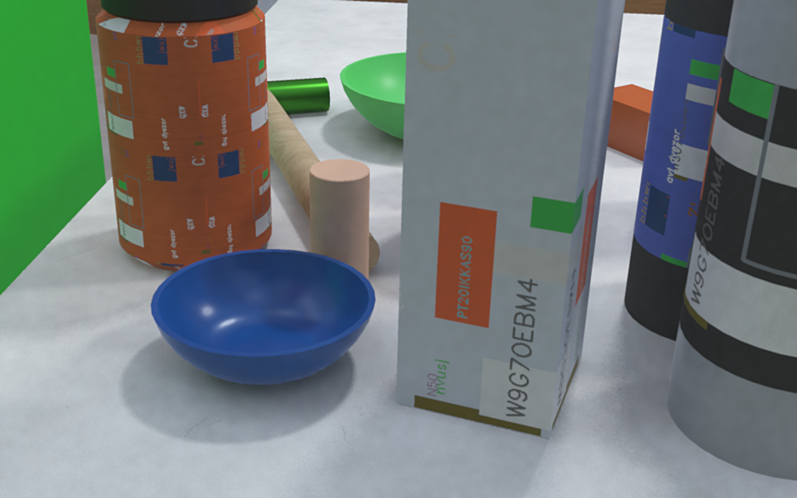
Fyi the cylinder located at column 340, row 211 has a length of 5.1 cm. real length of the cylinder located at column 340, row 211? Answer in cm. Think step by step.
True size ≈ 5.1 cm, as given
So the length is 5.1 cm.
